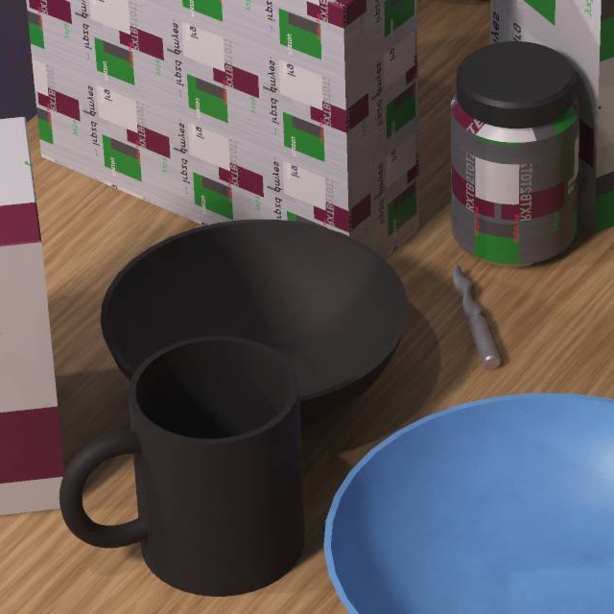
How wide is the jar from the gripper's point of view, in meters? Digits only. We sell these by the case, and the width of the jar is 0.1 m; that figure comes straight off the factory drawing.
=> 0.1
